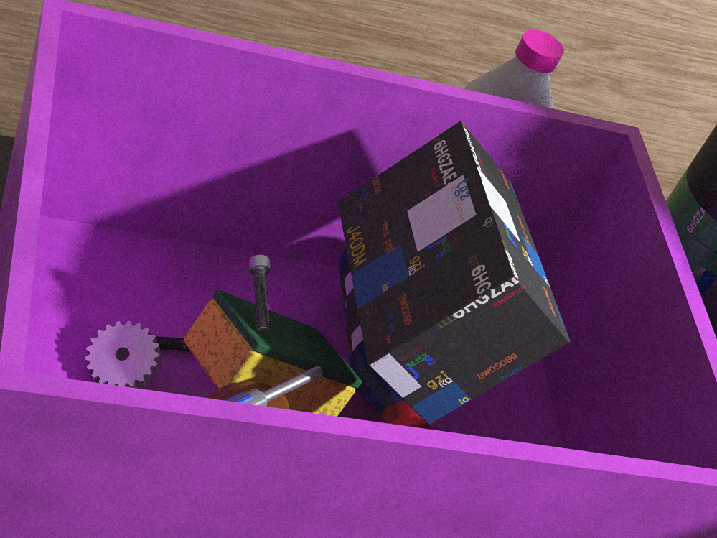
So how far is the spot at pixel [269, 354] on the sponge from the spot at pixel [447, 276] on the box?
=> 11.4 centimetres.
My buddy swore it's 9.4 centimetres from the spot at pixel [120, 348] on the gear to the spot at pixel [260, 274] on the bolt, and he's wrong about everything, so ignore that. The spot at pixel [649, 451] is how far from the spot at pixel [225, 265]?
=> 31.5 centimetres.
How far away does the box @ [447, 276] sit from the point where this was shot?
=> 74.6 centimetres.
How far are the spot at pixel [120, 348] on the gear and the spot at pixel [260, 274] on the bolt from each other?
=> 10 centimetres.
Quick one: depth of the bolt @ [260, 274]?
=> 79.6 centimetres.
